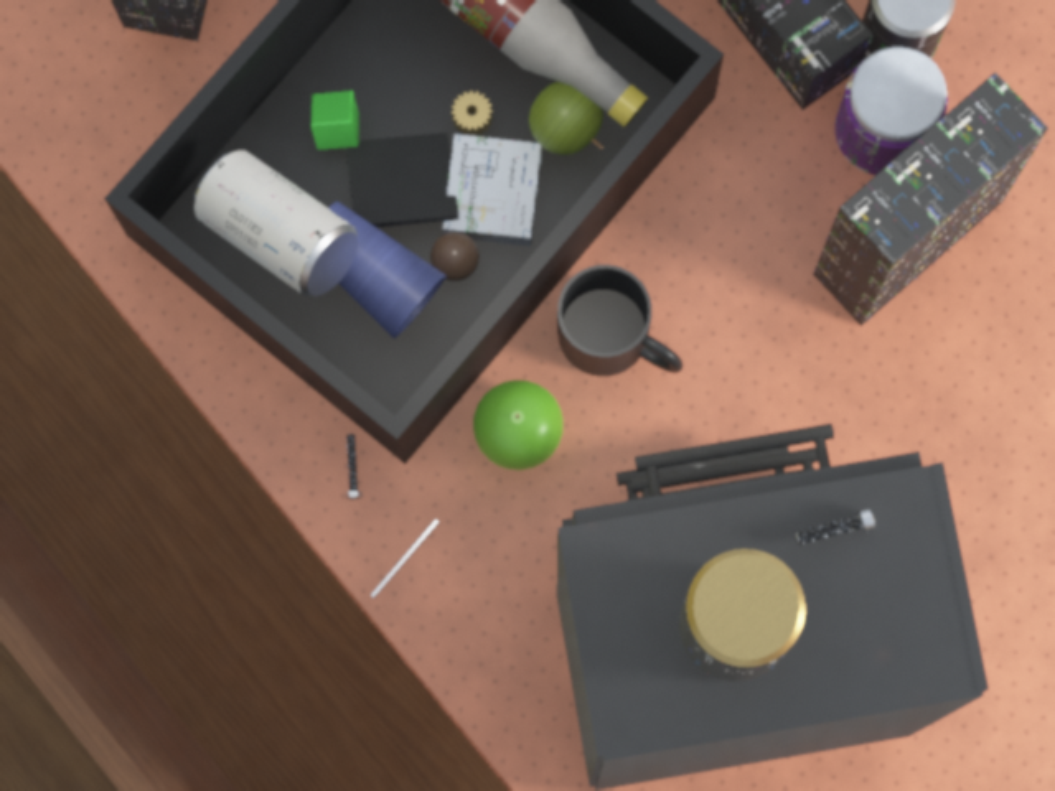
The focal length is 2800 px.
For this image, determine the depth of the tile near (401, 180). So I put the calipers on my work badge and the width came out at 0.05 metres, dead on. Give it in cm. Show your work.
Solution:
Real size: about 8.2 cm
Opposite edges: (349, 185), (449, 176)
Size in pixels = sqrt((449 - 349)^2 + (185 - 176)^2) = 100 px
Depth = focal length * real size / size in pixels = 2800 * 8.2 / 100 = 229.6 cm
